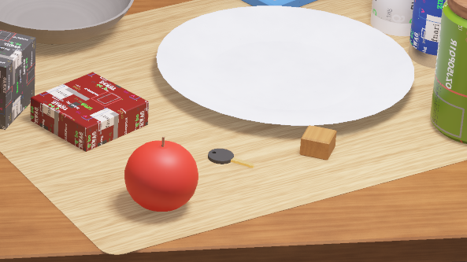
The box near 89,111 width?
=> 0.09 m.
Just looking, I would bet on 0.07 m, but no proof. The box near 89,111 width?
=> 0.09 m.
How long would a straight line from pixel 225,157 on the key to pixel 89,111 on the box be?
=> 0.14 m.
